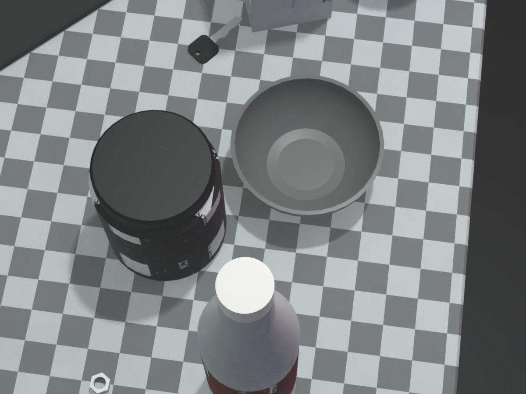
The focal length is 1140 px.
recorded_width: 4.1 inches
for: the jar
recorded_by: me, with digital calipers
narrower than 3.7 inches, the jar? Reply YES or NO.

NO

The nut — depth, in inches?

38.4 inches

